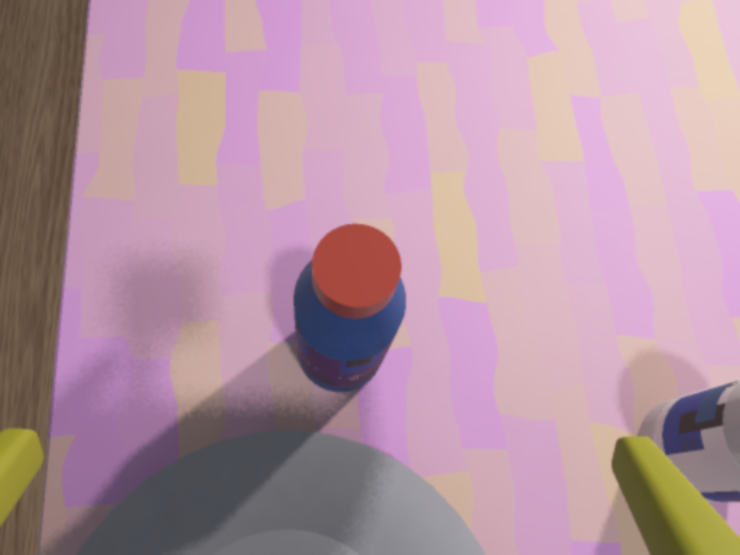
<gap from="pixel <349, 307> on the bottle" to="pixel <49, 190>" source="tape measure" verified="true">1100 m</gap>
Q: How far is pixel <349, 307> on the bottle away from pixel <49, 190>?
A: That 1100 m doesn't fit this picture. I'd estimate 1087 mm.
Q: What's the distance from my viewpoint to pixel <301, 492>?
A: Roughly 285 mm.
